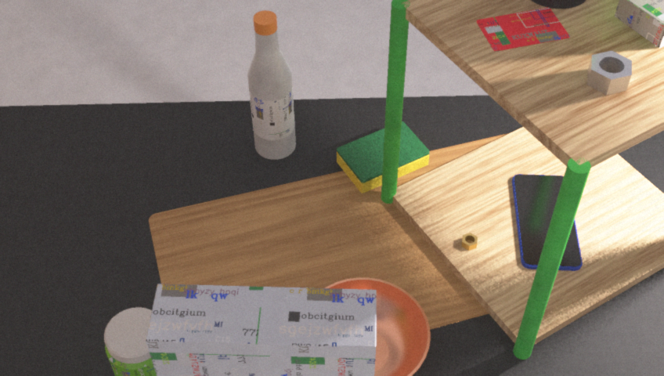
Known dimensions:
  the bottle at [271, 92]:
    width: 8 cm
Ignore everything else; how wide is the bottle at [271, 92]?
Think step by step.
Actual span = 8.0 cm (your figure)
No estimate is needed, so the answer is 8.0 cm.
